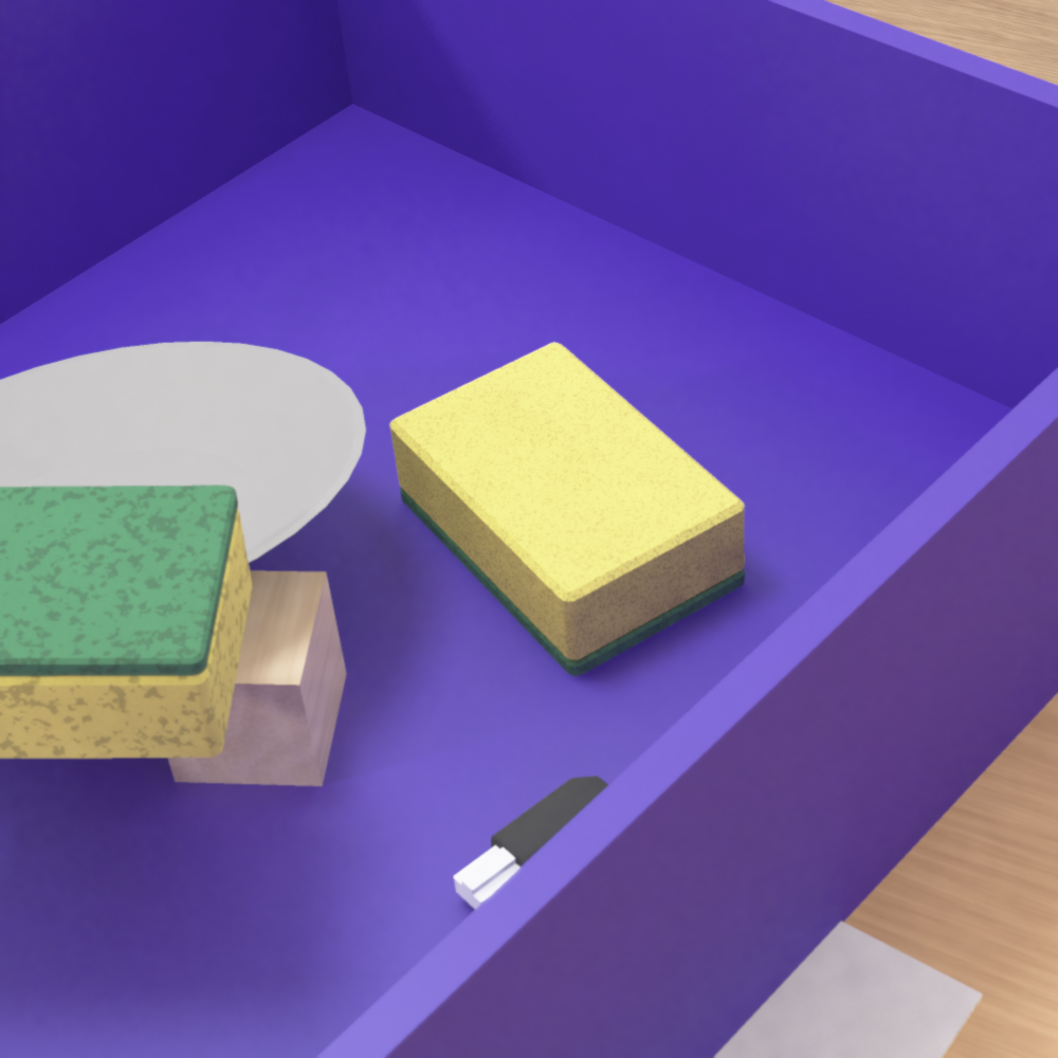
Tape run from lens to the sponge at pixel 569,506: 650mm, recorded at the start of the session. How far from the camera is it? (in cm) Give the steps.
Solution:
Distance ≈ 65.0 cm (your figure)
No estimate is needed, so the answer is 65.0 cm.
